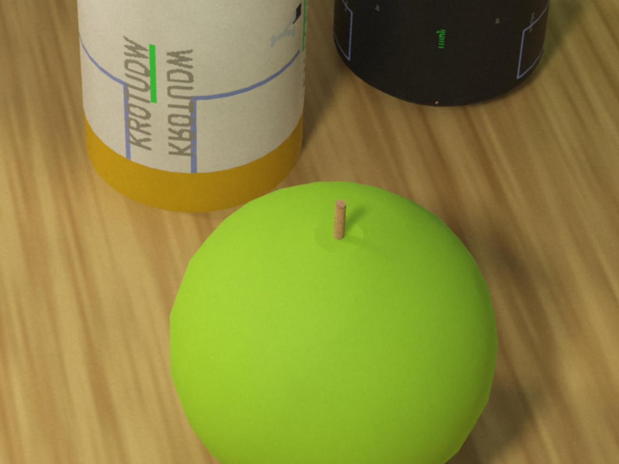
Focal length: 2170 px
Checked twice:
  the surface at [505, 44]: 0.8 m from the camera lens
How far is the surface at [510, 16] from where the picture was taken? 0.791 m
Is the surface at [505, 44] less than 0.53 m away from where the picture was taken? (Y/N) N
